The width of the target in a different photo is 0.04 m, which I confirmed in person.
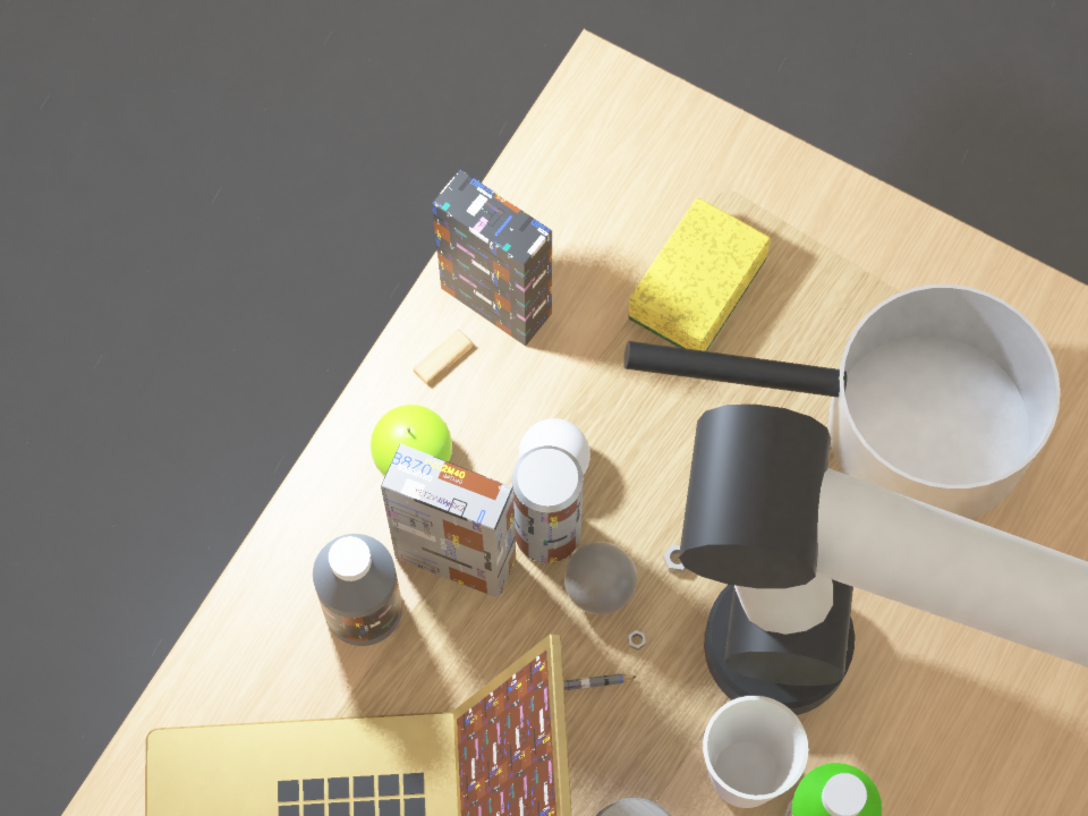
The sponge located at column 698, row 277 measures 0.08 m across.
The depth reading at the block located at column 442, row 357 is 1.85 m.
